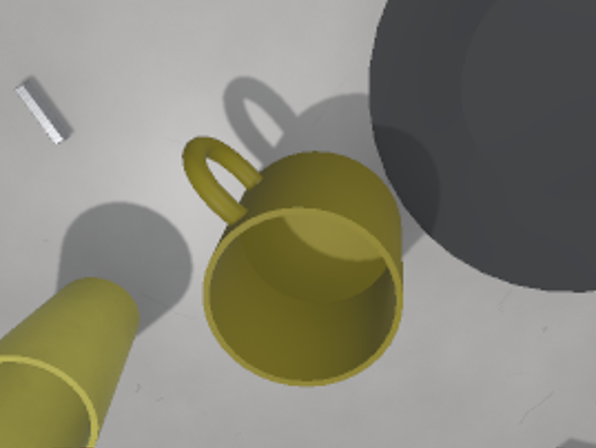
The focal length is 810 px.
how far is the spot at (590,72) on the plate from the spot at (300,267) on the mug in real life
~178 millimeters
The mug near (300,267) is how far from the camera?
~431 millimeters
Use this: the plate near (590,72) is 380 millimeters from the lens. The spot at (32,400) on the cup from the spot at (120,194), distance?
~111 millimeters
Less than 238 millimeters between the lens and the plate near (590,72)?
nope
